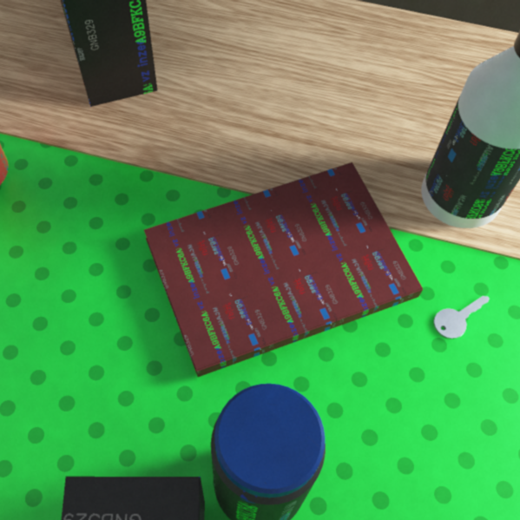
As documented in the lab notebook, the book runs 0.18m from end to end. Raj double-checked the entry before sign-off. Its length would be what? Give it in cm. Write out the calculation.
Actual size ≈ 18.0 cm (your figure)
No estimate is needed, so the answer is 18.0 cm.
